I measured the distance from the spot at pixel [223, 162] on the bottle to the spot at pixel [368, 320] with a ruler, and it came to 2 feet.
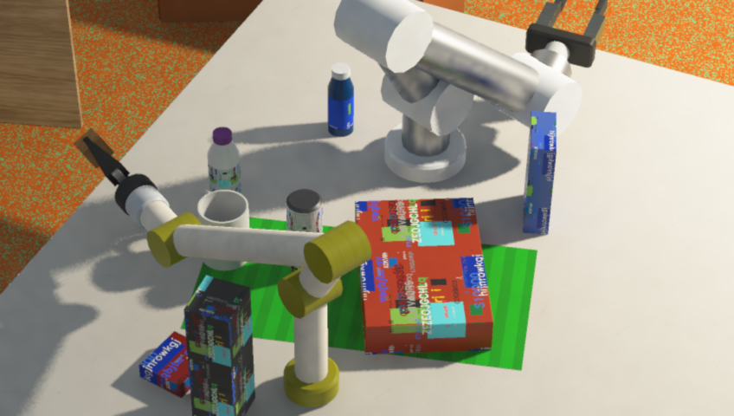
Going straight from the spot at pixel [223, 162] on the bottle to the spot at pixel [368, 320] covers 2 feet.
